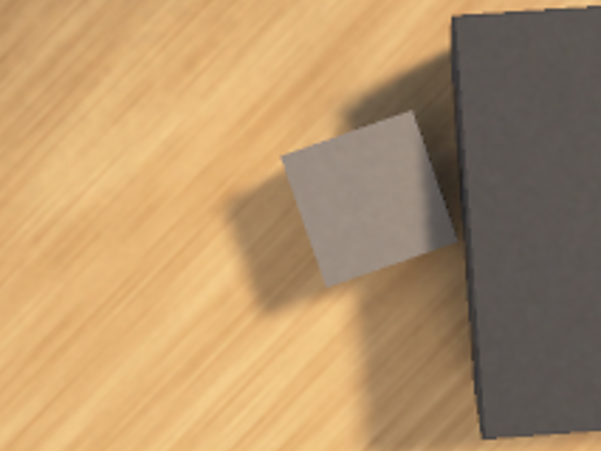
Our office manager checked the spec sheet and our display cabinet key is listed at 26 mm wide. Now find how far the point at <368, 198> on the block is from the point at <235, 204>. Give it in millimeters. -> 46 mm.
